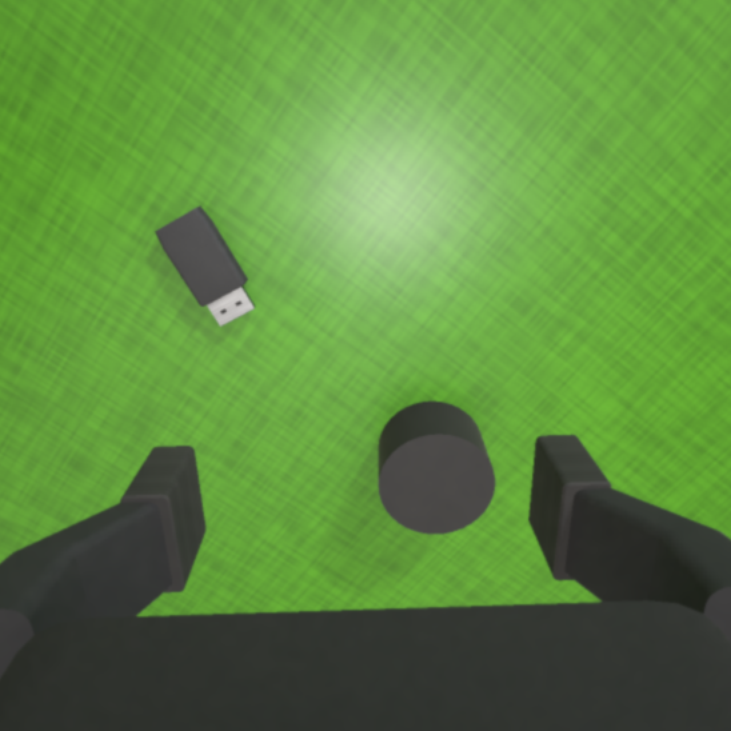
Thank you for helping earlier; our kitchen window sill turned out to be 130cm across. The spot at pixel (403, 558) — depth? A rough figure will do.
The spot at pixel (403, 558) sits about 25cm away.
